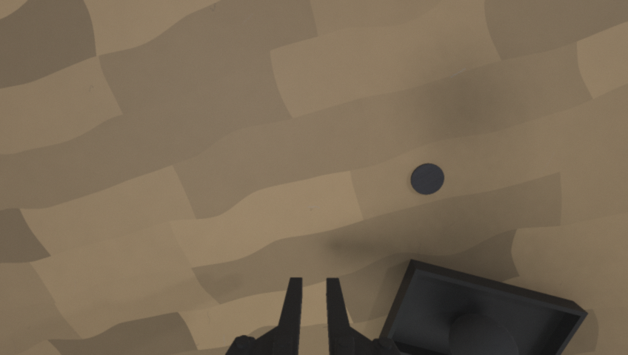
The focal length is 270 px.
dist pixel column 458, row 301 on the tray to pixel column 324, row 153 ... 144 mm.
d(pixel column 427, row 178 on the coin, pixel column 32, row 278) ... 311 mm.
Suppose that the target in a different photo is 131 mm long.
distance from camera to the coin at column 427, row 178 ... 172 mm.
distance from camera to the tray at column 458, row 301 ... 194 mm.
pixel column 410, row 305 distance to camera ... 197 mm.
